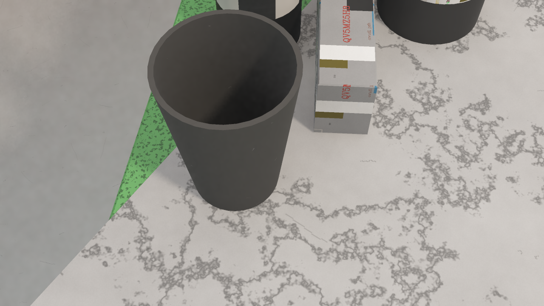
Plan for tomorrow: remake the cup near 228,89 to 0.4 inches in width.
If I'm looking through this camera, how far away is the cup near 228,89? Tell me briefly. The distance from the camera to the cup near 228,89 is 15.1 inches.
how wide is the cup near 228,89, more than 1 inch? yep
